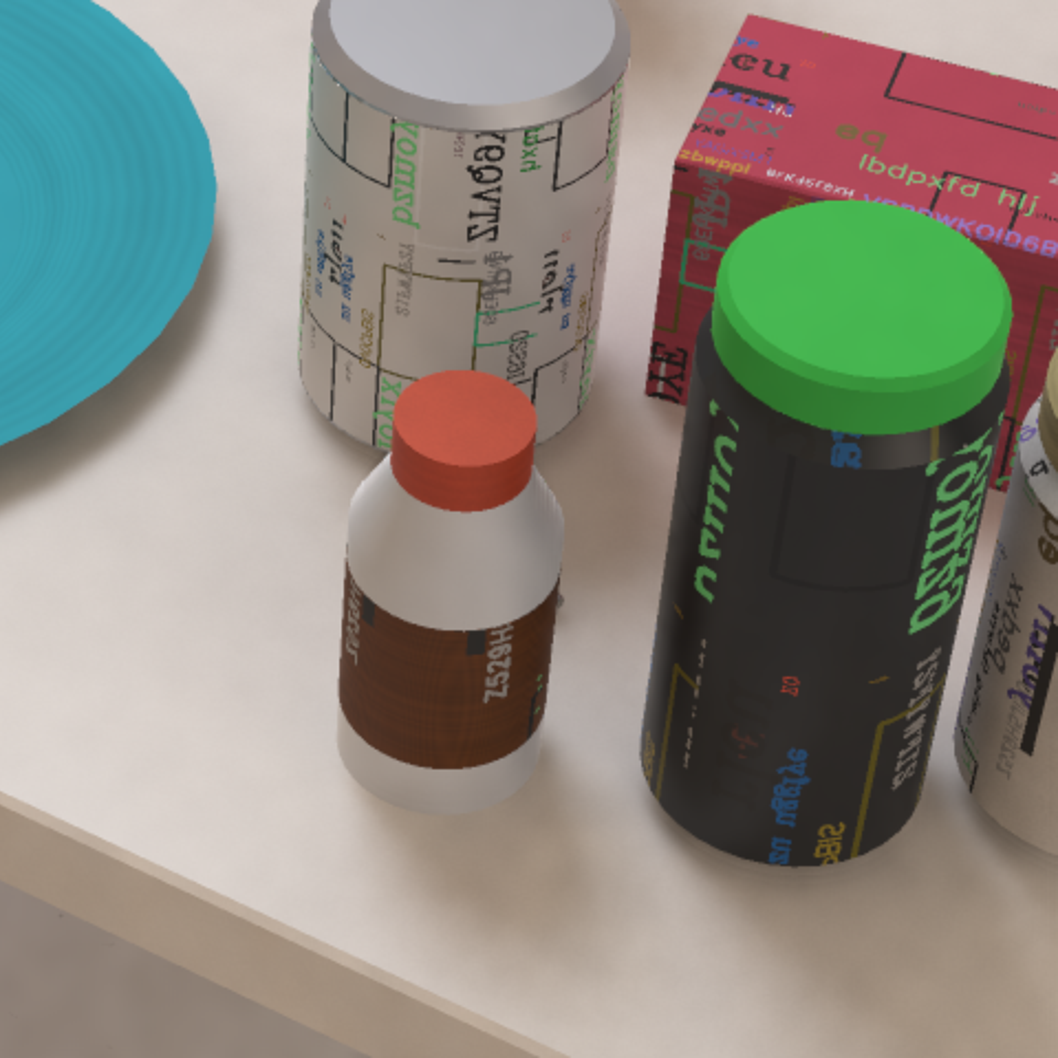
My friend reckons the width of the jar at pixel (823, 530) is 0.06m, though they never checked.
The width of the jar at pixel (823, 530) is 0.062m.
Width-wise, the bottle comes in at 0.045m.
